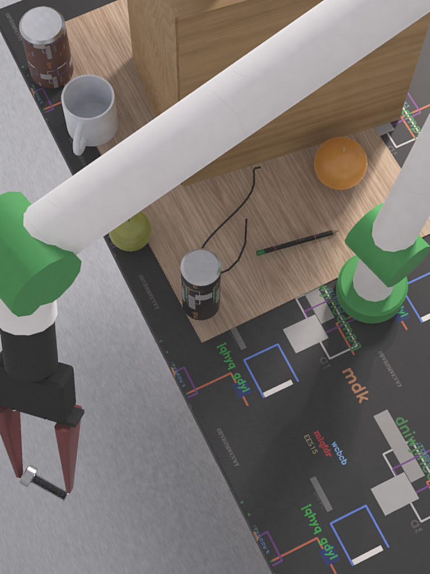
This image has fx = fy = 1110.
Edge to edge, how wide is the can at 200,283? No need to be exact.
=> About 2 inches.
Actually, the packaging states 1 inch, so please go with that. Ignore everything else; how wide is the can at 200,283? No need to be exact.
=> 1 inch.
